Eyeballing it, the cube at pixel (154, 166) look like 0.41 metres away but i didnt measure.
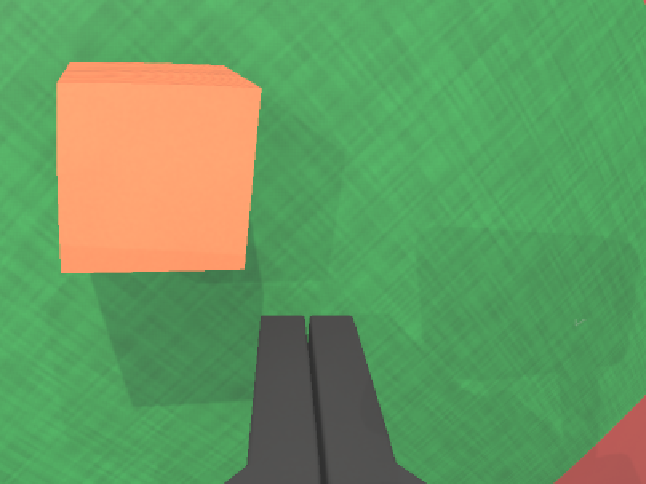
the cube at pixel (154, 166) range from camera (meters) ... 0.082
